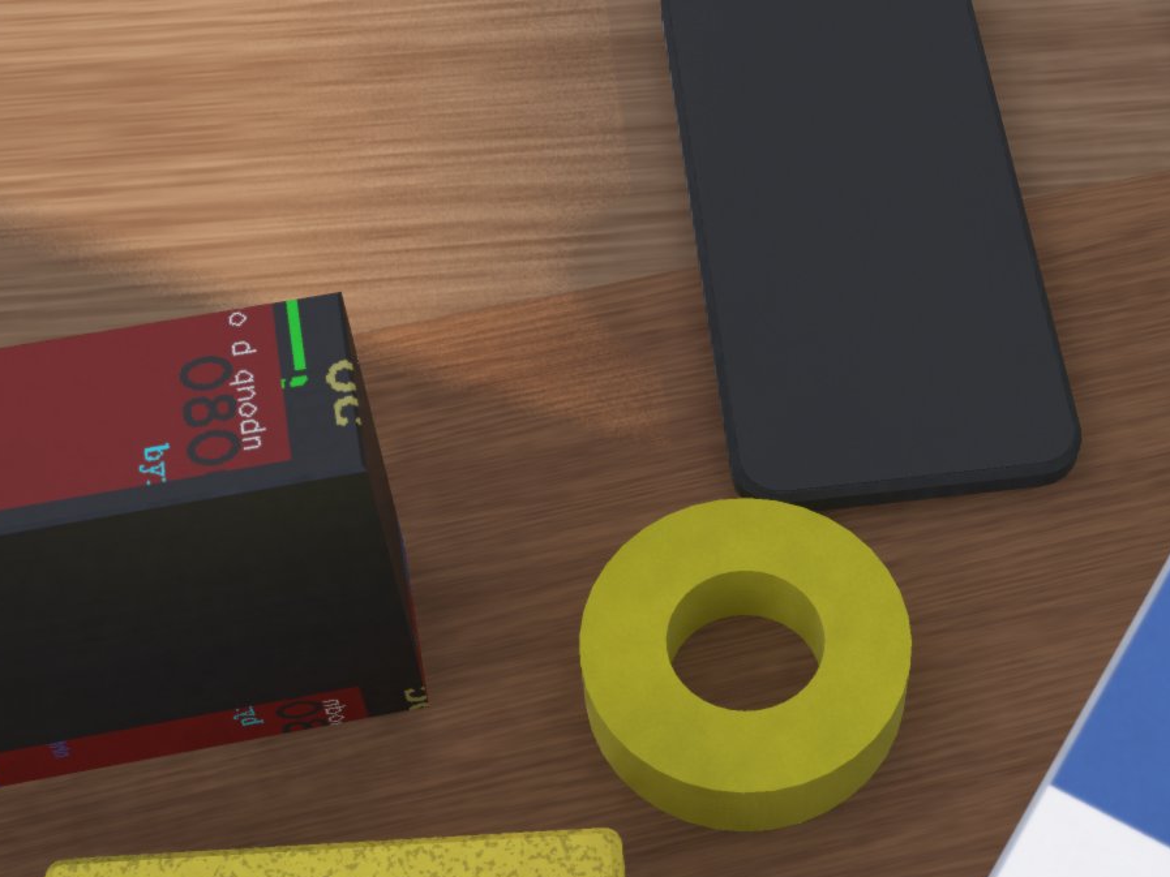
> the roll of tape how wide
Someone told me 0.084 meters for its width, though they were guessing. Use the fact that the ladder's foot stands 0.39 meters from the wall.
Roughly 0.066 meters.
